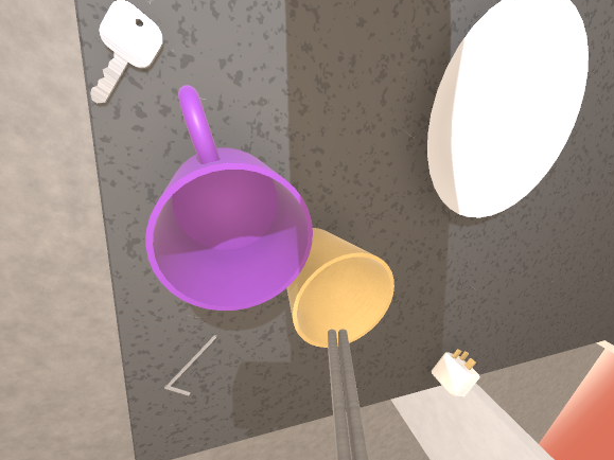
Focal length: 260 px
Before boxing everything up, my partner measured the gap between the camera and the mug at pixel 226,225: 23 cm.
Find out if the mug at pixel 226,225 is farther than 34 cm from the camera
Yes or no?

no

